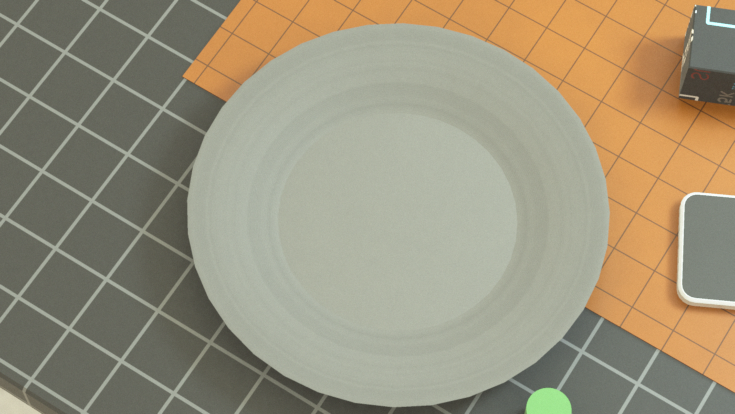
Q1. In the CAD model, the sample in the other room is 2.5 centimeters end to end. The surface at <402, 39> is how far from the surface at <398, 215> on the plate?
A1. roughly 10.9 centimeters

